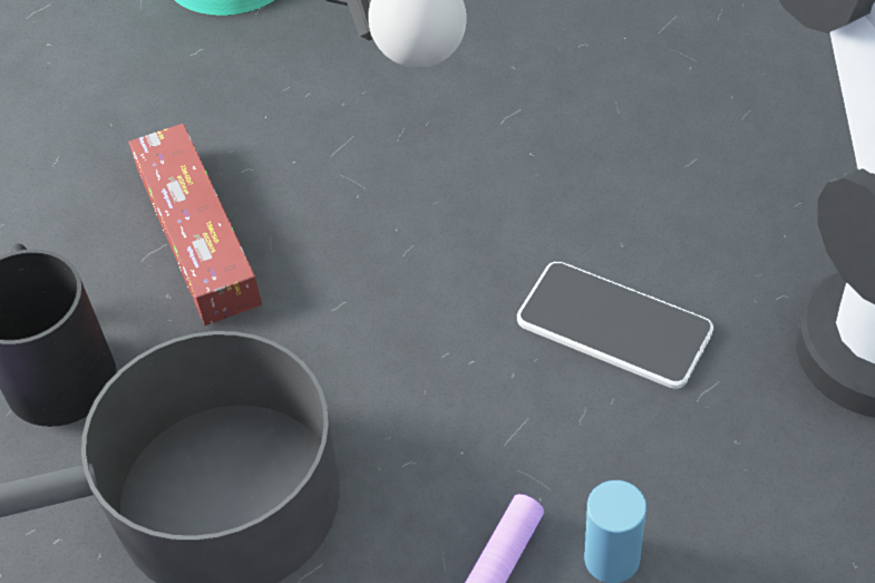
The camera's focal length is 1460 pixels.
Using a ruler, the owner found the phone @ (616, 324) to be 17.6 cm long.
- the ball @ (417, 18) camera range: 115.9 cm
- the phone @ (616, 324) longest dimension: 17.6 cm
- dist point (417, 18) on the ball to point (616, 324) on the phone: 39.1 cm
